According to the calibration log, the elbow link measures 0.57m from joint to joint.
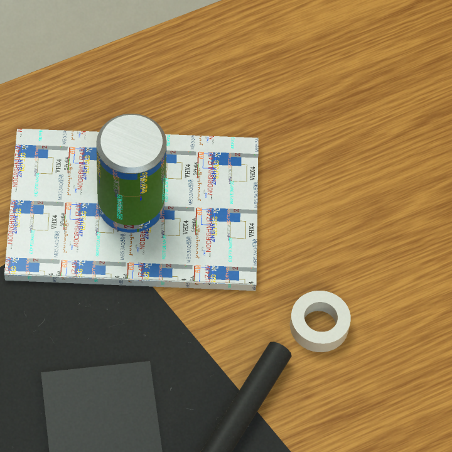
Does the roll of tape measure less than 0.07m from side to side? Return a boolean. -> true
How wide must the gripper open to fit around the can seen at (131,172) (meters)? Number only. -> 0.06
